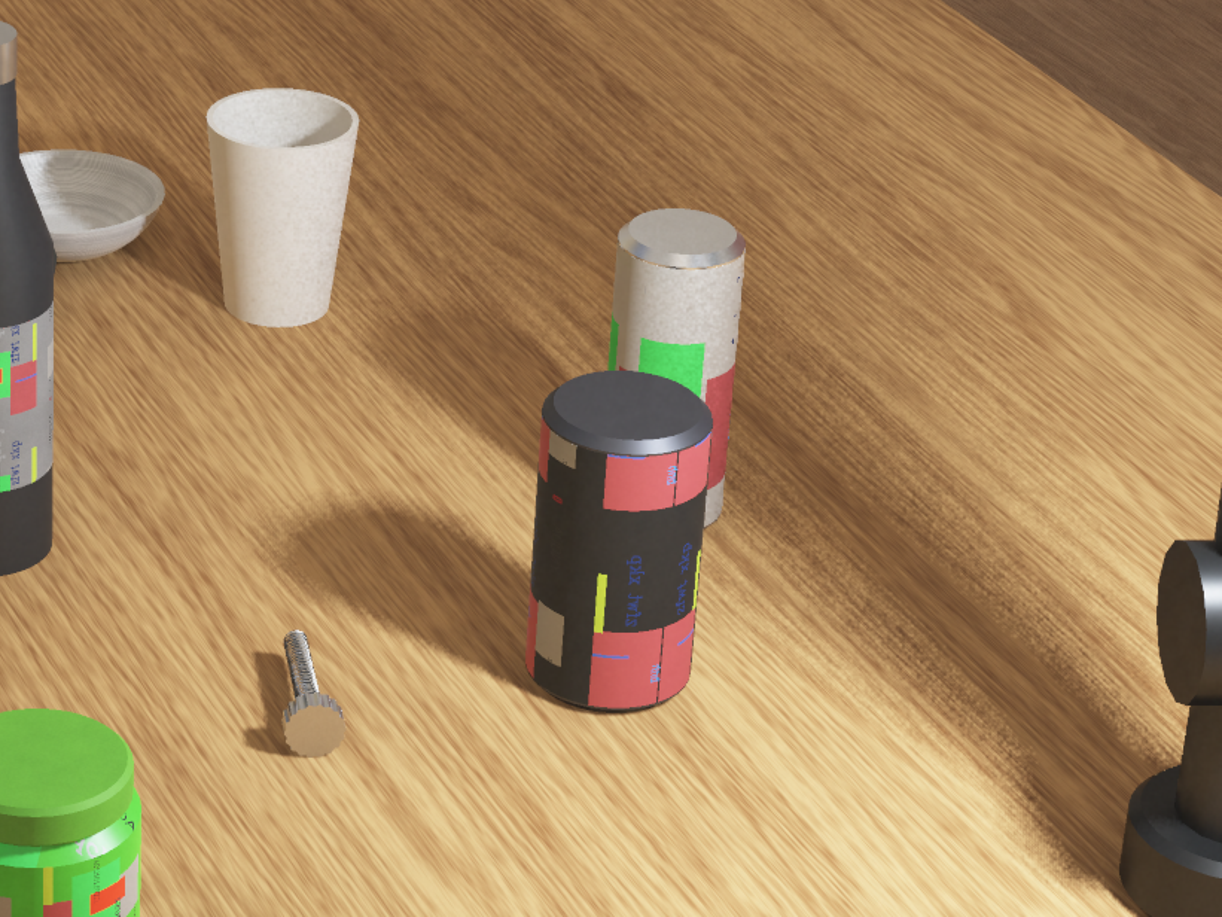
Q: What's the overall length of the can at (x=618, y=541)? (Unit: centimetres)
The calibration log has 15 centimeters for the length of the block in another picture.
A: around 13 centimeters
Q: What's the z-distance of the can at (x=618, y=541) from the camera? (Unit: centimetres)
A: around 152 centimeters
